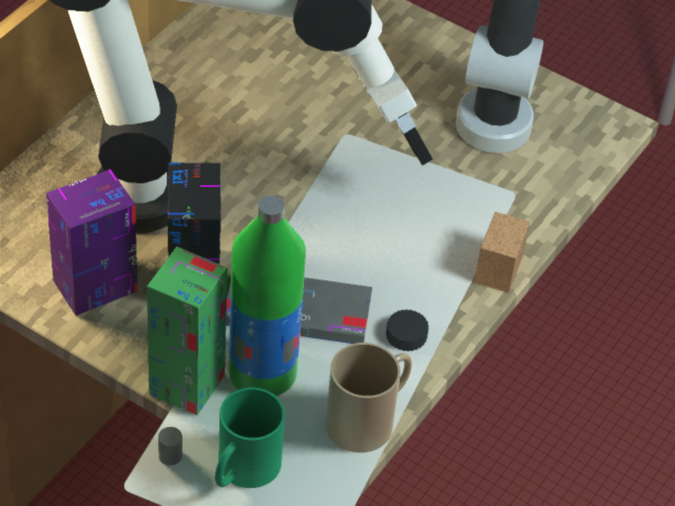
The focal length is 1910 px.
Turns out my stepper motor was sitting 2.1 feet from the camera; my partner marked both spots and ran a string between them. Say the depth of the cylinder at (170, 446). About 7.5 feet
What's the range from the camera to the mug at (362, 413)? About 7.5 feet
